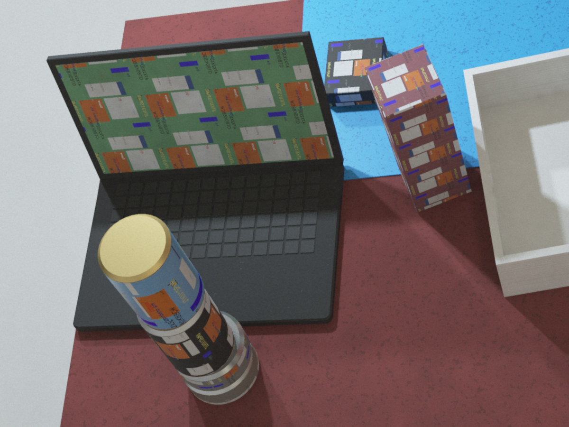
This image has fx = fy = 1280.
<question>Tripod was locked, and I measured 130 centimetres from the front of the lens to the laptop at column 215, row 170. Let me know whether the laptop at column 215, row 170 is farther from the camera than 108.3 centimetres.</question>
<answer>Yes.</answer>
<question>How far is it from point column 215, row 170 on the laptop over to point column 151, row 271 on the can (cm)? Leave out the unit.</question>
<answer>33.2</answer>
